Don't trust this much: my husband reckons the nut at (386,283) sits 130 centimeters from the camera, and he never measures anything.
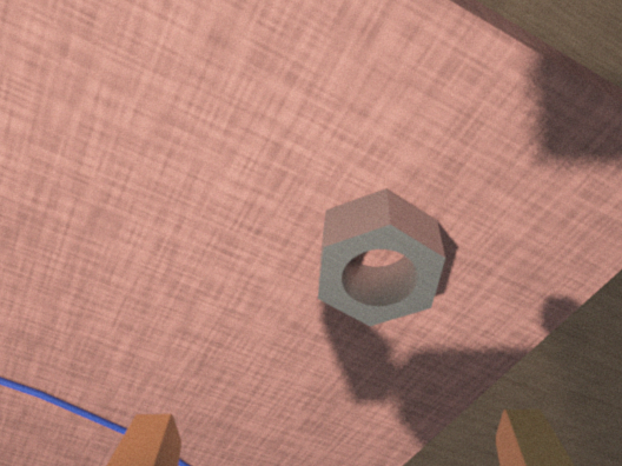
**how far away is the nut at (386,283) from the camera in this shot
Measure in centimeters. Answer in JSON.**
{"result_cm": 20}

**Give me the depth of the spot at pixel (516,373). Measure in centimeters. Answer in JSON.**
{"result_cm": 132.1}

